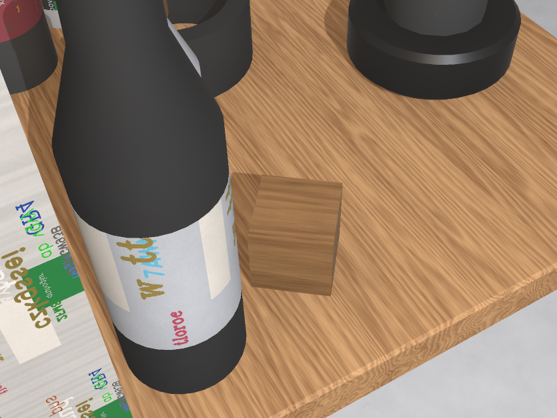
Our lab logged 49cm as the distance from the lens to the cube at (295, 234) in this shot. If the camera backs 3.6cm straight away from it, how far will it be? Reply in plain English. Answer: Going by the figure you gave, it's 52.6cm.
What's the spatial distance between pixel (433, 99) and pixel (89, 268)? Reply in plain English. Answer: The 3D distance between pixel (433, 99) and pixel (89, 268) comes to 32.1cm.
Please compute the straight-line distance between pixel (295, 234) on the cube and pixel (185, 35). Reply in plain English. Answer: Straight-line distance, pixel (295, 234) on the cube to pixel (185, 35): 22.1cm.
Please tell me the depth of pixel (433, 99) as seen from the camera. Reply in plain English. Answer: The z-distance from the camera to pixel (433, 99) is 65cm.
